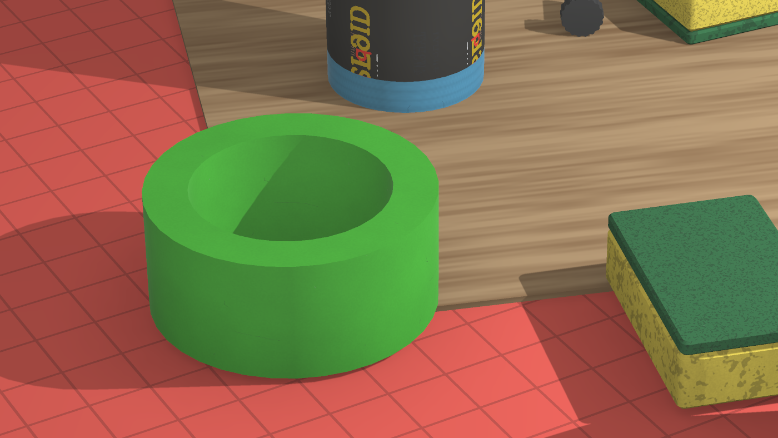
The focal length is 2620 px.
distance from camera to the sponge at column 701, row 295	93.5 cm
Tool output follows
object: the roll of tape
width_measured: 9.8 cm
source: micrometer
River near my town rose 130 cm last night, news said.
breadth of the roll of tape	9.8 cm
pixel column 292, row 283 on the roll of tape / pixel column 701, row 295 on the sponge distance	13.4 cm
